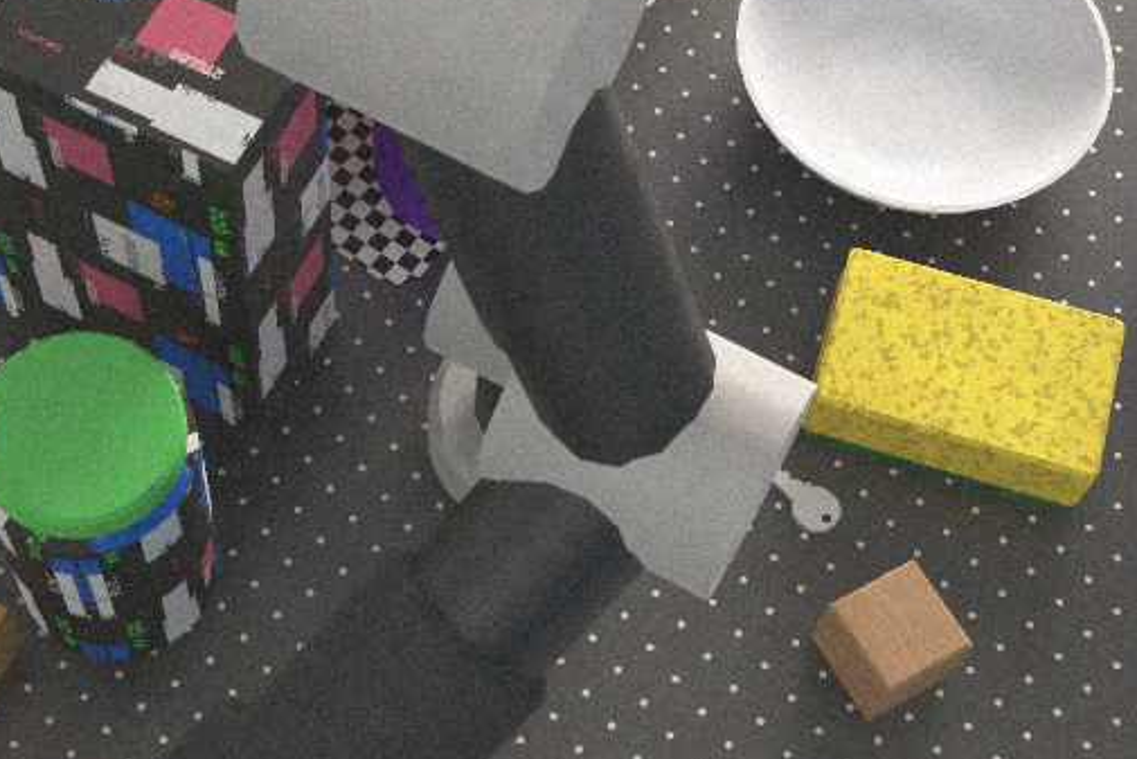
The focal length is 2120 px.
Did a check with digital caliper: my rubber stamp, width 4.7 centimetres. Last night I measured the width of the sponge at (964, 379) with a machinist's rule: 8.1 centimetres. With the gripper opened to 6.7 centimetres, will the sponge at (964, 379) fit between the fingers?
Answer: No.
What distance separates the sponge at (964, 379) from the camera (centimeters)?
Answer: 85.8 centimetres.
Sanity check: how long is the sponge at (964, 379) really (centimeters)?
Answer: 11.6 centimetres.
